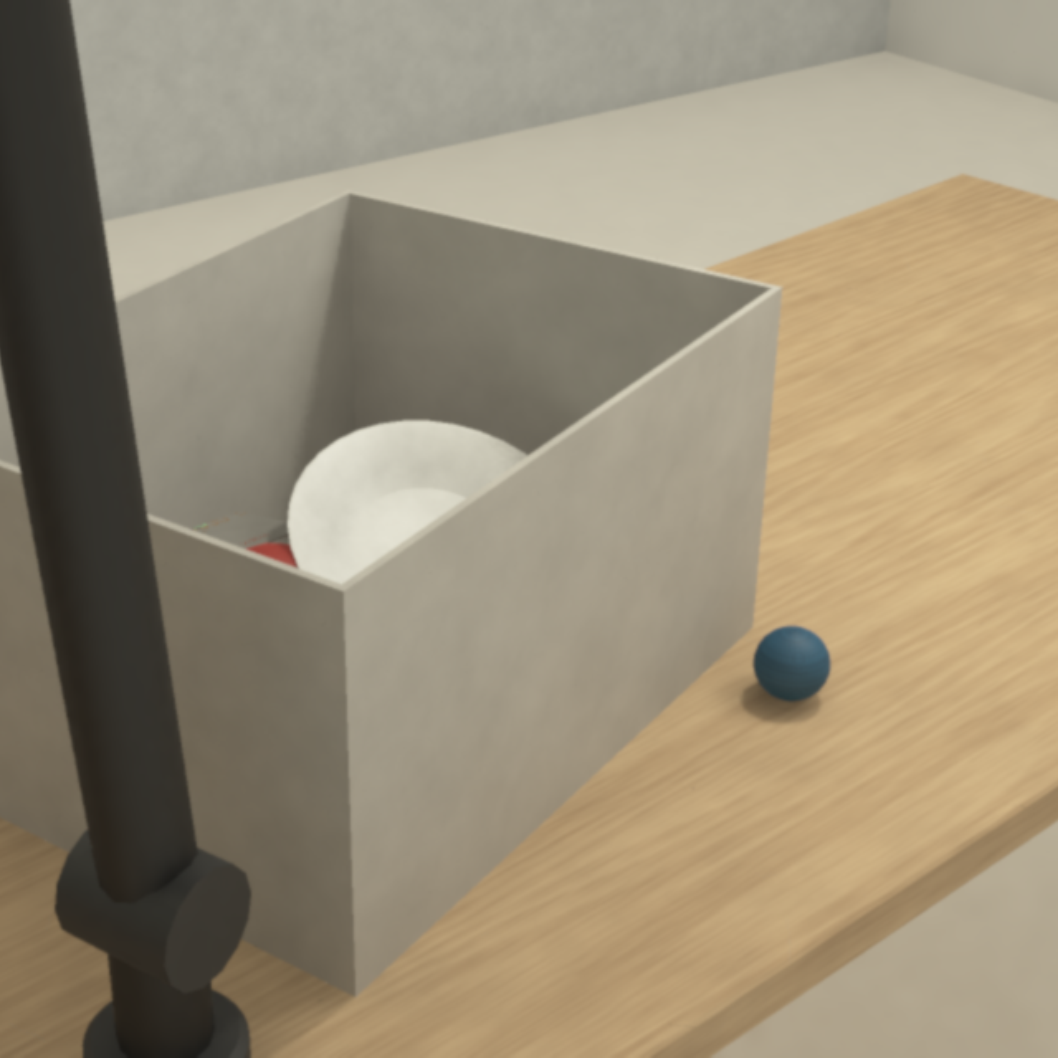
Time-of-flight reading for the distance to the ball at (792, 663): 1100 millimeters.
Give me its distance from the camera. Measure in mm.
It's 1100 millimeters, as stated.

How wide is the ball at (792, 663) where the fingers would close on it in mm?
42 millimeters

